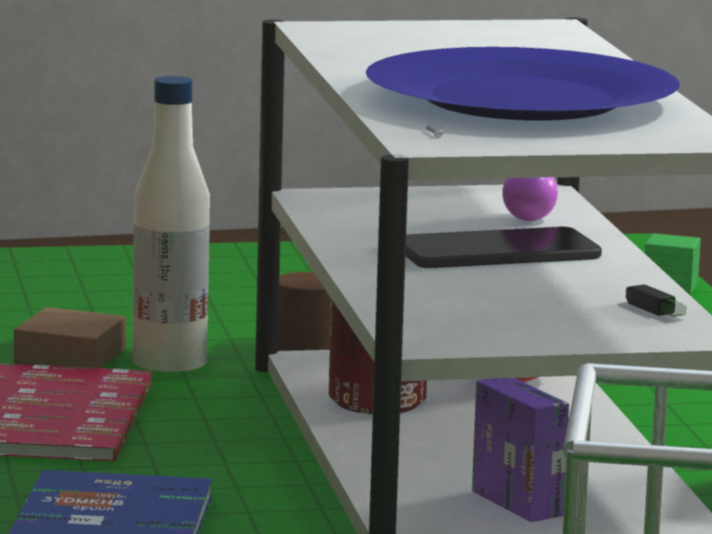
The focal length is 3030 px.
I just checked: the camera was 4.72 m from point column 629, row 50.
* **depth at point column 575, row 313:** 1.66 m.
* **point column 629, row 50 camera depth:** 4.72 m.
